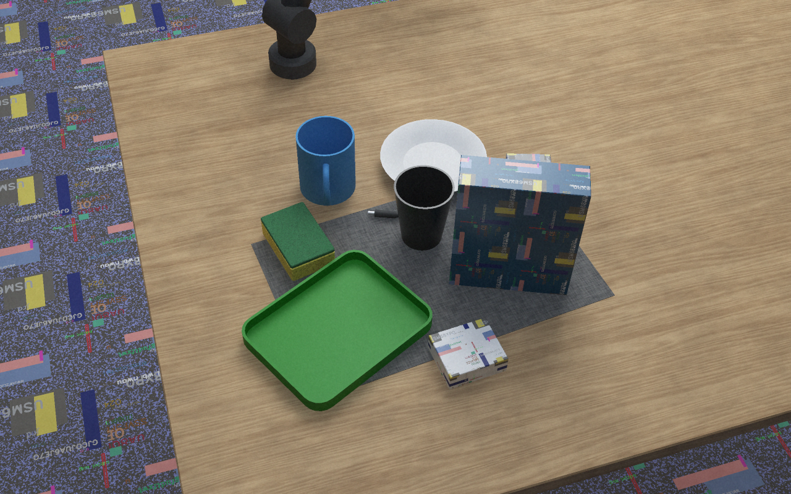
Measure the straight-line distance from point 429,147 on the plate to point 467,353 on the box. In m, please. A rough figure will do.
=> ~0.4 m
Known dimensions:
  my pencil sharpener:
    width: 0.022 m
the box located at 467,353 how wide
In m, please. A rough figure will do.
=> About 0.1 m across.
